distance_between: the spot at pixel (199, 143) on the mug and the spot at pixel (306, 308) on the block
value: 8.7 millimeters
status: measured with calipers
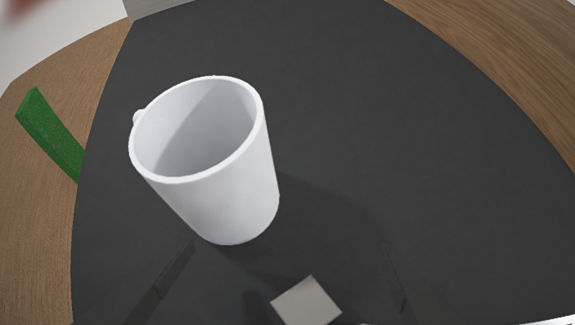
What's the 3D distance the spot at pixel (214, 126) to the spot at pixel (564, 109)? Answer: around 539 millimeters
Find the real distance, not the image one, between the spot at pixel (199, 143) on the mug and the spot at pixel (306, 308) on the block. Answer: It looks closer to 133 millimeters, so I'd double-check that 8.7 millimeters.
